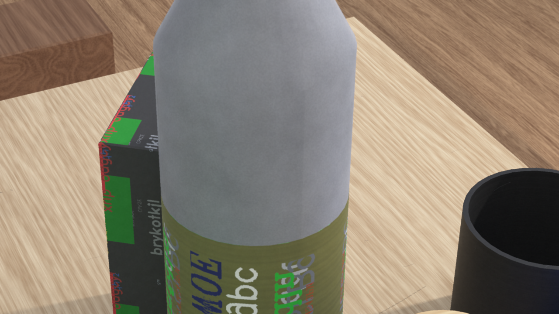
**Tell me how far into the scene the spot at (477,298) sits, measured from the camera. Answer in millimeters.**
670 millimetres.

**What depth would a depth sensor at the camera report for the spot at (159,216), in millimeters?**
605 millimetres from the camera.

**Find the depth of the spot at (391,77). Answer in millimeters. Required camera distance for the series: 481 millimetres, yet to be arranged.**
It's 956 millimetres away.

